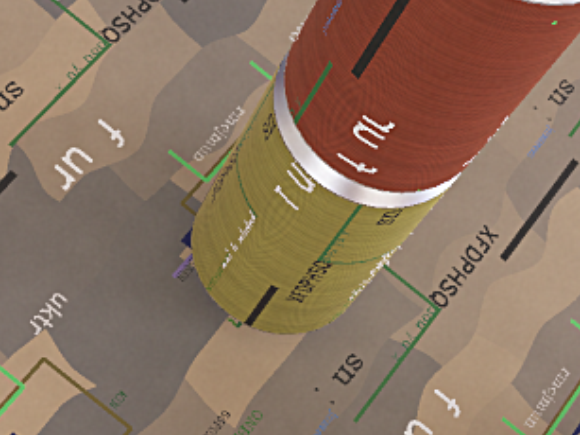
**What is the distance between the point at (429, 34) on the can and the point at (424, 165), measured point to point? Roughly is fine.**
Approximately 7 centimeters.

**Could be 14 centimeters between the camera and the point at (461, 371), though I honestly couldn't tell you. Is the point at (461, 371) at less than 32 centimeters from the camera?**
no

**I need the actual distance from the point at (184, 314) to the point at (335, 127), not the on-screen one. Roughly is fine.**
Estimated: 15 centimeters.

